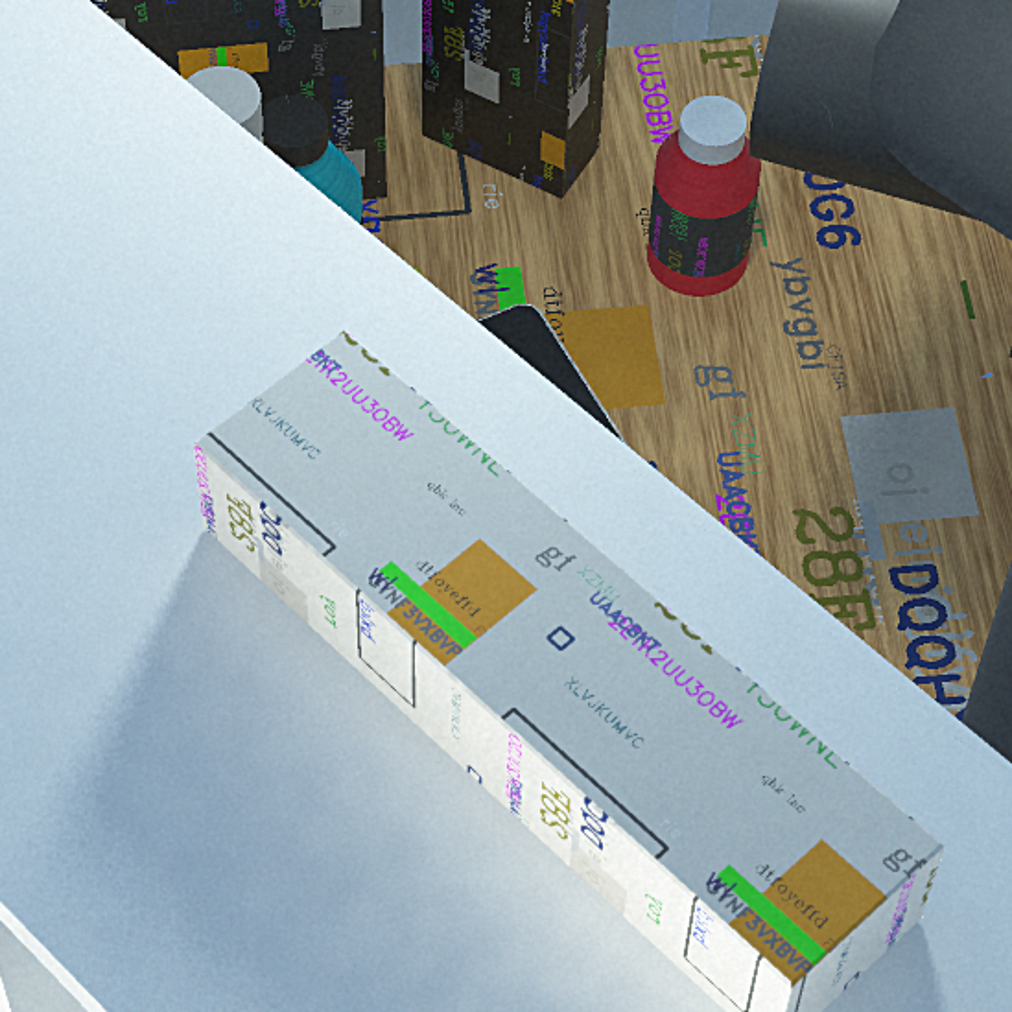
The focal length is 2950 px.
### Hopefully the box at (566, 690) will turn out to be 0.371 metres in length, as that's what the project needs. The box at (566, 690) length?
approx. 0.193 metres

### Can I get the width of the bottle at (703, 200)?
approx. 0.046 metres

